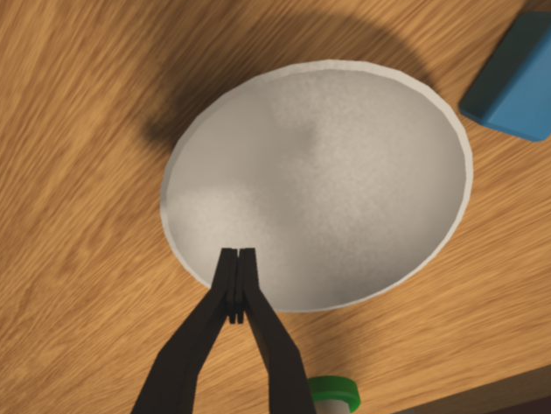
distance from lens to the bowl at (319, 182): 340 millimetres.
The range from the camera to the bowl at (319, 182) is 340 millimetres.
